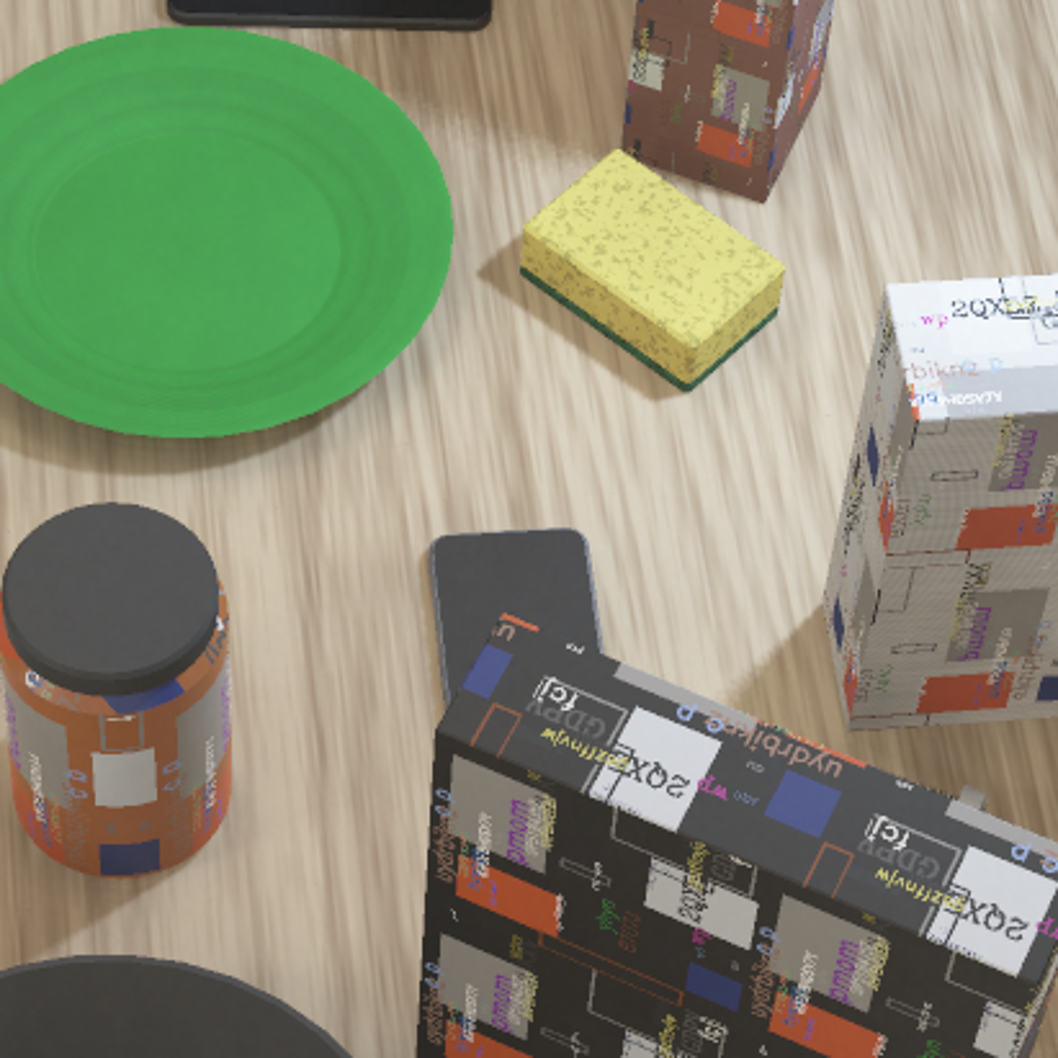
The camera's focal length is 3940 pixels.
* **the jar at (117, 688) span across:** 0.08 metres
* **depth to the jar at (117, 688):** 1.46 metres
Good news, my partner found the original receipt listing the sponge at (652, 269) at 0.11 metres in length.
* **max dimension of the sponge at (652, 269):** 0.11 metres
